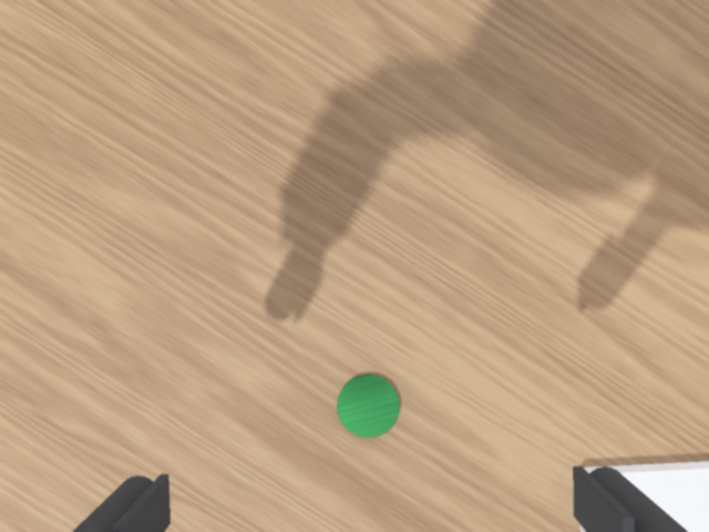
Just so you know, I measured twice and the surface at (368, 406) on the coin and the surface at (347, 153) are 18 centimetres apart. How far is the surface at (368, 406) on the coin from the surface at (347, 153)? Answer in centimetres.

18 centimetres.

